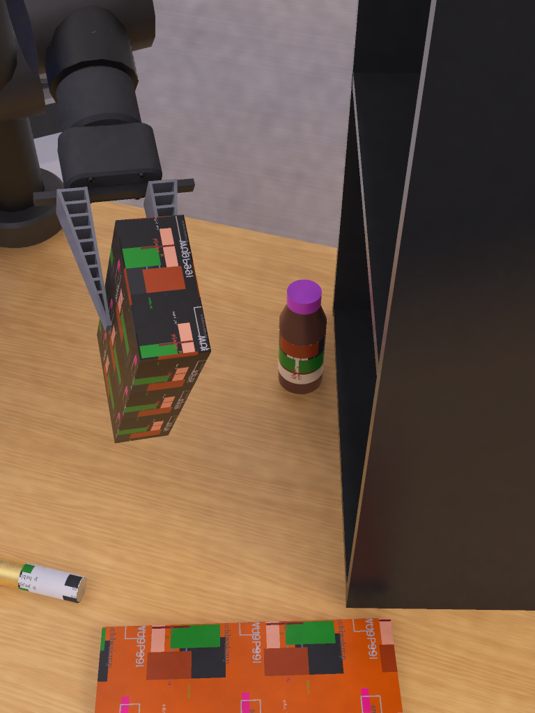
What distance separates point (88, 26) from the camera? Approx. 0.631 meters.
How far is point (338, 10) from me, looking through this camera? Approx. 1.152 meters.
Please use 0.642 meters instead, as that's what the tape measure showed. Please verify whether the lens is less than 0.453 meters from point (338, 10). No.
